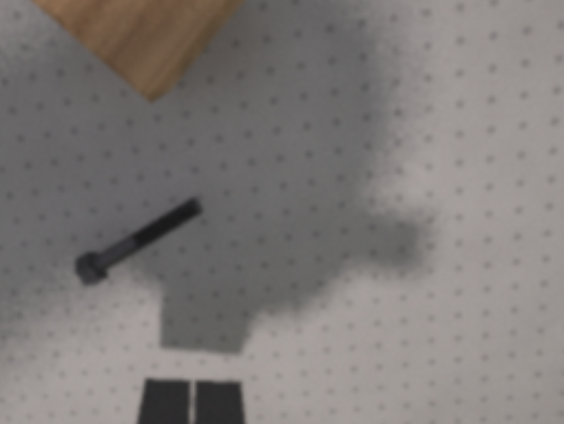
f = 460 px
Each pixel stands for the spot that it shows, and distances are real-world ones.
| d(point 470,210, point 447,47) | 4.8 cm. |
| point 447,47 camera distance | 13.1 cm. |
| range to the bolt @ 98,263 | 13.4 cm. |
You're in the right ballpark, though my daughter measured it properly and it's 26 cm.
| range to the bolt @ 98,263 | 26 cm. |
